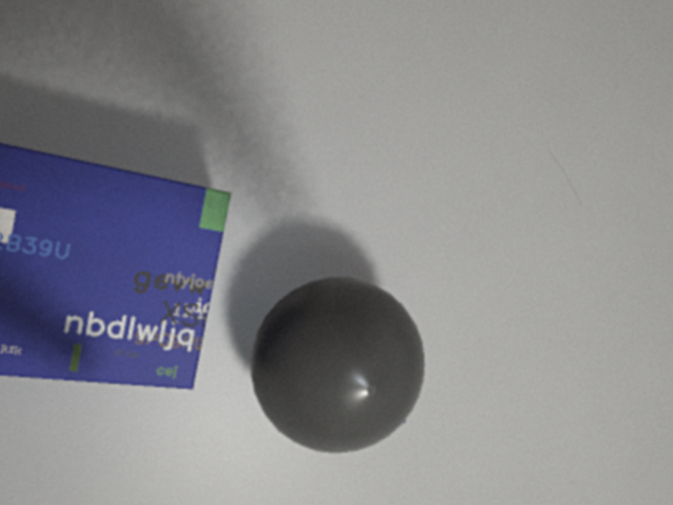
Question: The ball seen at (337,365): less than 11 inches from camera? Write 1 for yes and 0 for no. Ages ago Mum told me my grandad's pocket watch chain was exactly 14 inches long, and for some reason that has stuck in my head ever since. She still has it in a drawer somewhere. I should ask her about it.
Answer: 1

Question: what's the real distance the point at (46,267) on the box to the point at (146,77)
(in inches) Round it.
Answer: 3 inches

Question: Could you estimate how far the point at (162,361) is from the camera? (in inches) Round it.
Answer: 8 inches

